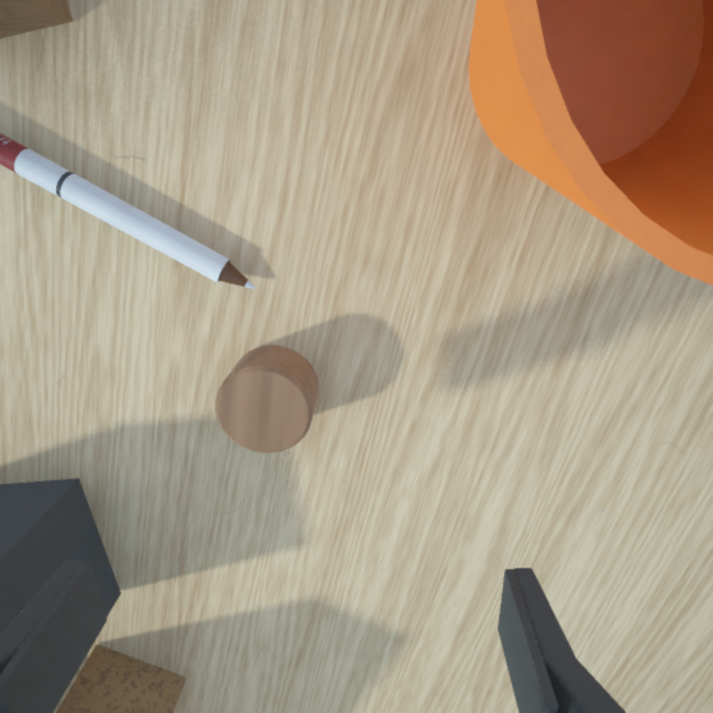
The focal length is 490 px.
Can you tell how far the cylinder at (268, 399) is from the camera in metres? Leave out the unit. 0.144
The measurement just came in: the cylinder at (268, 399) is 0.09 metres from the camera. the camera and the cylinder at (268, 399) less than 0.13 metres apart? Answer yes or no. yes
